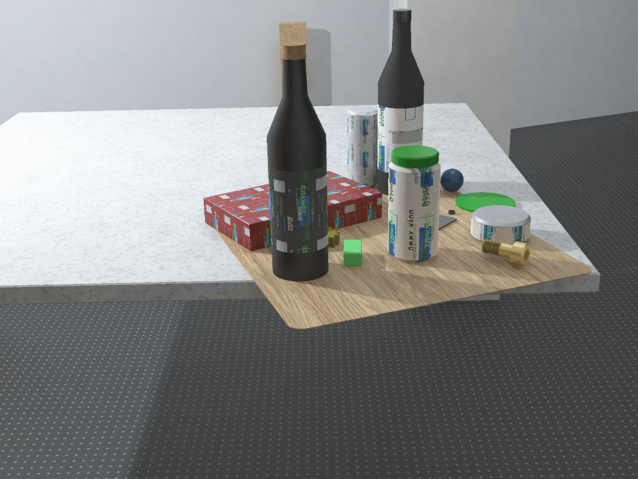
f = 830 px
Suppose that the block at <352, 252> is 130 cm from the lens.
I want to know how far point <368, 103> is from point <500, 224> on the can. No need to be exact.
355 cm
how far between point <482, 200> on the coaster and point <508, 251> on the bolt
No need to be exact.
29 cm
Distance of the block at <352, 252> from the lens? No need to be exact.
130 cm
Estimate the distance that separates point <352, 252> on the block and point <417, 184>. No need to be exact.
15 cm
